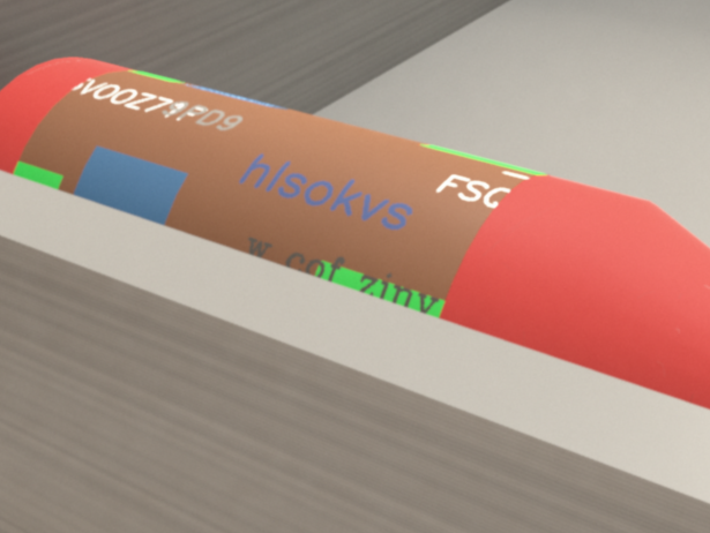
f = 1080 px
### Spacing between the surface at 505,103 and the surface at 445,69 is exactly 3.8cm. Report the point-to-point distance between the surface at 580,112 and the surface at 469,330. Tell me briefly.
As the crow flies, the surface at 580,112 to the surface at 469,330 is 26.1cm.

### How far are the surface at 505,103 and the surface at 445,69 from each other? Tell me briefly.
Between the surface at 505,103 and the surface at 445,69, the distance is 3.8cm.

